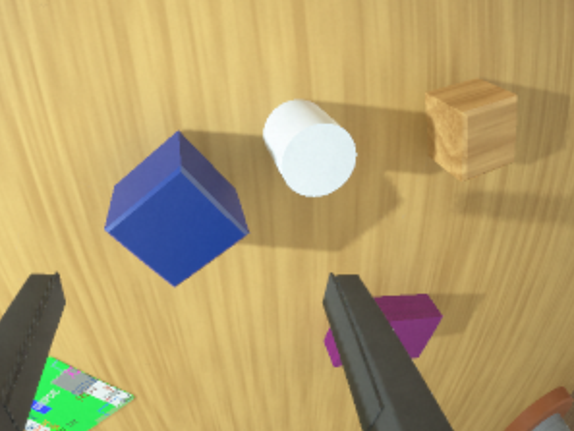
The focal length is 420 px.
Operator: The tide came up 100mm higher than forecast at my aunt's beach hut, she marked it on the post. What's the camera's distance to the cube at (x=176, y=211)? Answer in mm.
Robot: 119mm.
